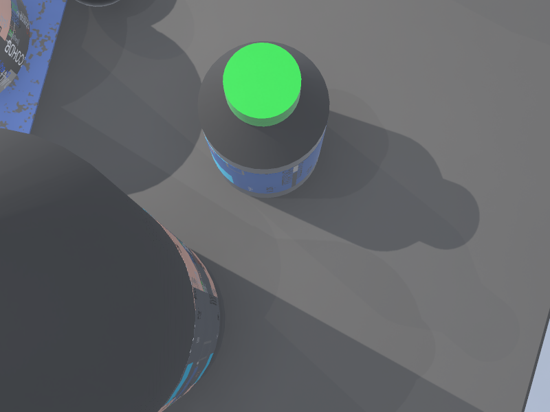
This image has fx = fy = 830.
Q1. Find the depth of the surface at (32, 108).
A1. About 17.1 inches

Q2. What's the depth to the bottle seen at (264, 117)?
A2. About 12.4 inches

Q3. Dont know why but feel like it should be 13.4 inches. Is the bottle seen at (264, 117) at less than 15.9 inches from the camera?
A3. Yes

